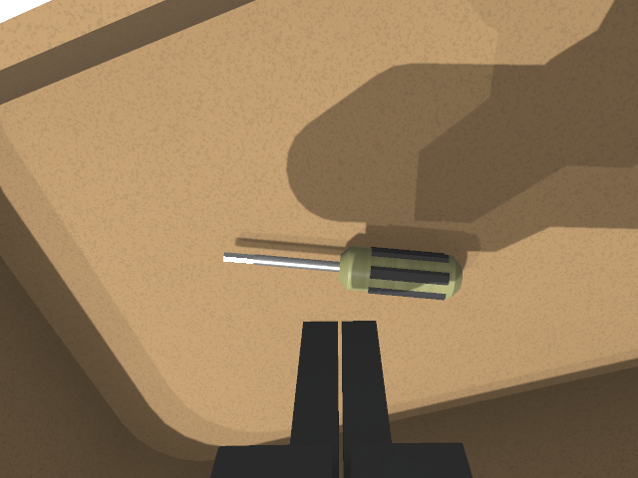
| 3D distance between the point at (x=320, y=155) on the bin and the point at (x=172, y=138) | 4.7cm |
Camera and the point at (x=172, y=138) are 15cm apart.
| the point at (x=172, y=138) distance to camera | 15cm |
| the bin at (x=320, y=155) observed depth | 14.8cm |
